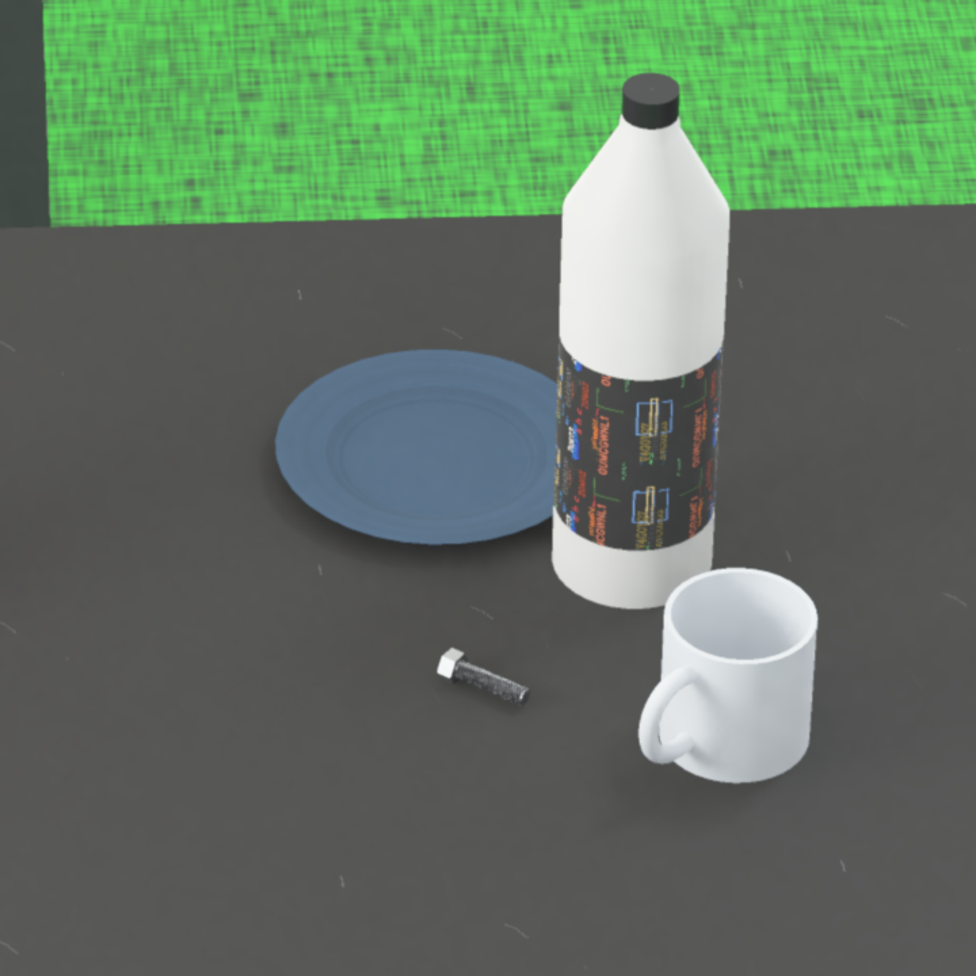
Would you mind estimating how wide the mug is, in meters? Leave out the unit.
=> 0.08
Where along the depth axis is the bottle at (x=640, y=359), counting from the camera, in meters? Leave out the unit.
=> 3.09
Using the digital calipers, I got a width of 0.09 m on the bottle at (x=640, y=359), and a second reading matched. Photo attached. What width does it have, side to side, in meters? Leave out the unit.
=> 0.09
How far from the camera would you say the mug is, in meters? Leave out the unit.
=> 3.13
